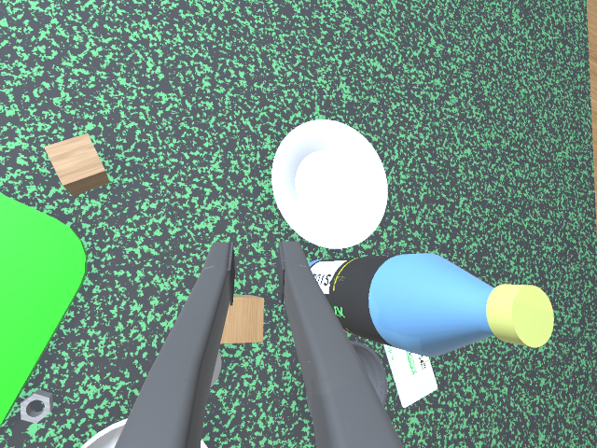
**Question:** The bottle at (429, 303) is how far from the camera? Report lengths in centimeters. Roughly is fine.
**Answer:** 21 cm

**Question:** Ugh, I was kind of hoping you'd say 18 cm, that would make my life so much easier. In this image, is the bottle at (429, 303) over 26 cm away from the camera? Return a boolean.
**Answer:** false

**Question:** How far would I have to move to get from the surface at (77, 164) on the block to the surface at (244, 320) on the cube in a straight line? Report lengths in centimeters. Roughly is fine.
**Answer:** 18 cm

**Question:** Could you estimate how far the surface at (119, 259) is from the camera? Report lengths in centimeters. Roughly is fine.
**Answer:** 29 cm

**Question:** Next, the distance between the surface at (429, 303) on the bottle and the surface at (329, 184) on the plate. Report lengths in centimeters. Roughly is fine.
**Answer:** 20 cm

